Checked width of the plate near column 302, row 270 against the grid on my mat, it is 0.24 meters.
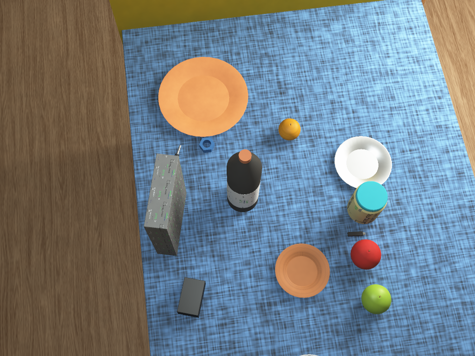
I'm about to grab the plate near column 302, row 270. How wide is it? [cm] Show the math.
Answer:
Real size = 24.0 cm (your figure)
There's nothing to calculate: the width is 24.0 cm.
